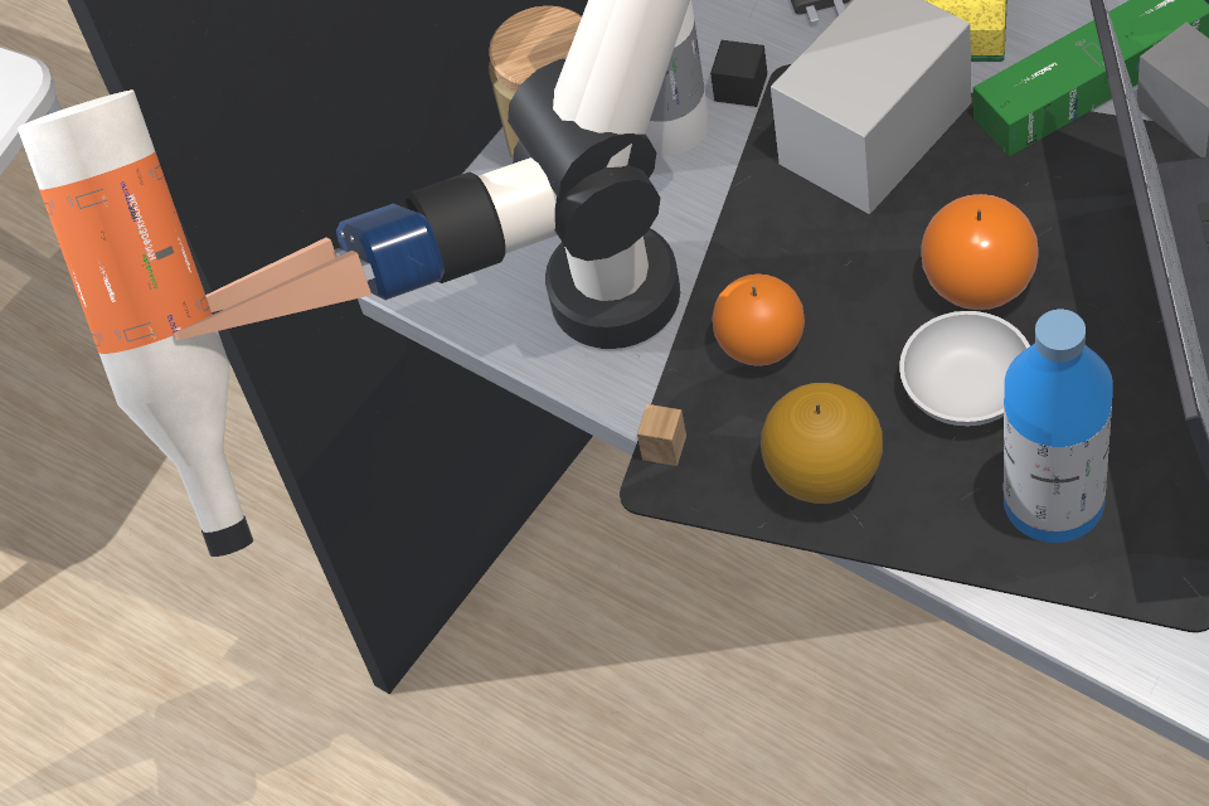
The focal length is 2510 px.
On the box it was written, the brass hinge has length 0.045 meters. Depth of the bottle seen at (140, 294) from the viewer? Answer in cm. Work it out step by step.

Real size ~ 30.5 cm
Edge pixels: (74, 106), (231, 552)
Size in pixels = sqrt((231 - 74)**2 + (552 - 106)**2) = 473 px
Depth = focal length * real size / size in pixels = 2510 * 30.5 / 473 = 161.8 cm
